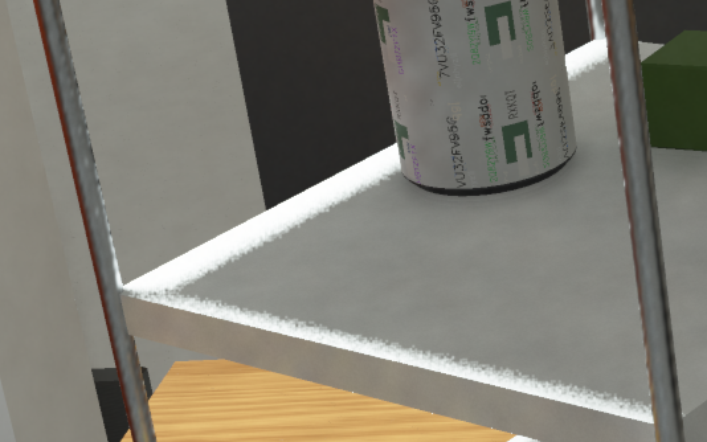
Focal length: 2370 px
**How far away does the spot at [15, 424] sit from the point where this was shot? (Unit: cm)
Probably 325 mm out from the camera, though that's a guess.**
221.8 cm

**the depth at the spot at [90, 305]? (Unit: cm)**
348.4 cm

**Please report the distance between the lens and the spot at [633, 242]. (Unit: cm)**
72.4 cm

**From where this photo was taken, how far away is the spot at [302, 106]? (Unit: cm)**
149.4 cm

